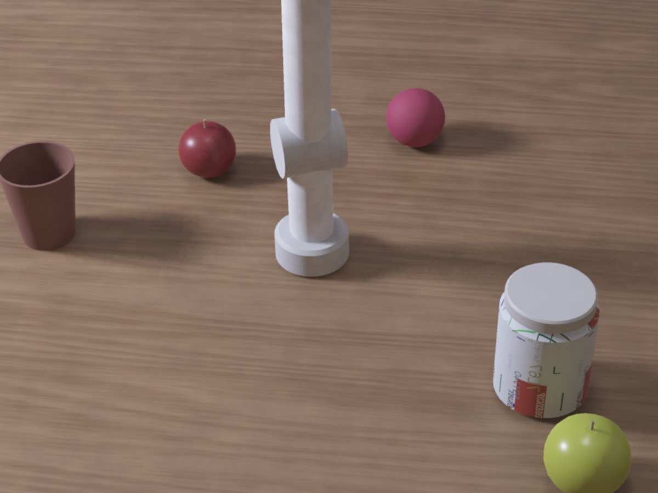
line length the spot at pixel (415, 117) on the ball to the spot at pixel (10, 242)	45.7 centimeters.
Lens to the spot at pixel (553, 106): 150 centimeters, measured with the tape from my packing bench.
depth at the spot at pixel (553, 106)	150 centimeters.
